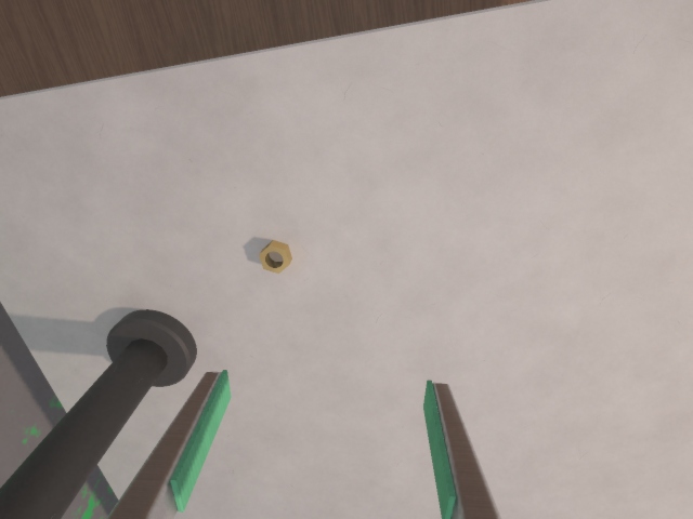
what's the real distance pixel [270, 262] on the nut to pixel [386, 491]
Roughly 34.9 cm in a straight line.

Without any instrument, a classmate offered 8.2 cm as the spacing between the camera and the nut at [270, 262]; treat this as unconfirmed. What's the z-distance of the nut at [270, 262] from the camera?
Somewhere near 37.3 cm.

